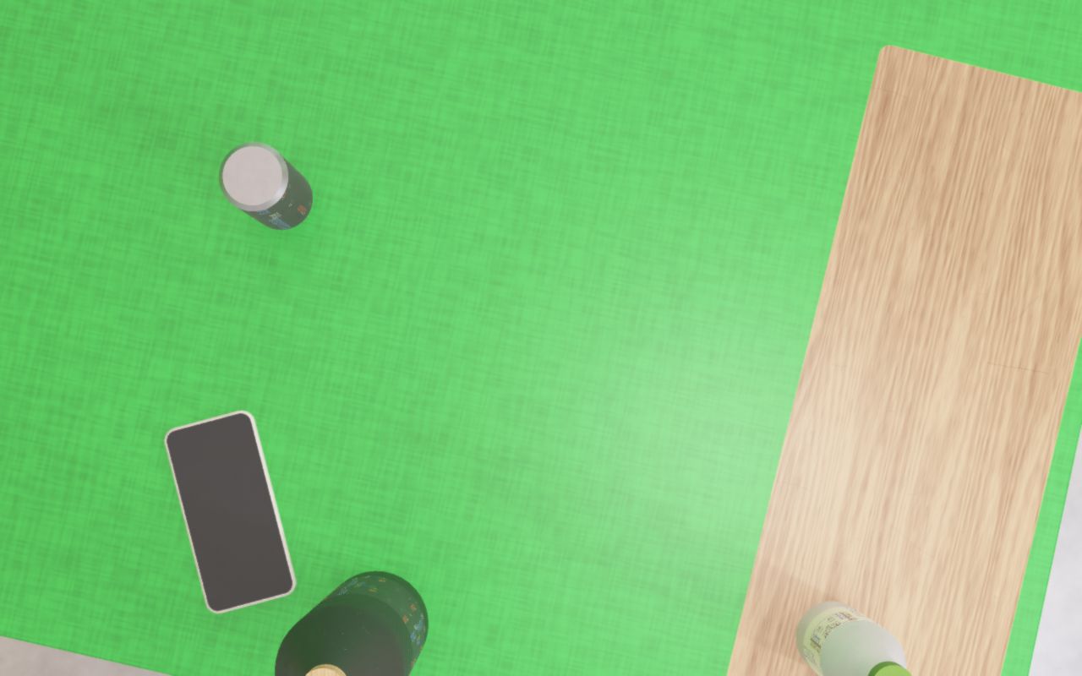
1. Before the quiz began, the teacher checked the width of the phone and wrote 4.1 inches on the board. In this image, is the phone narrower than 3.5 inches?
No
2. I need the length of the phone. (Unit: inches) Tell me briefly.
The span of the phone along its longest direction is 8.4 inches.
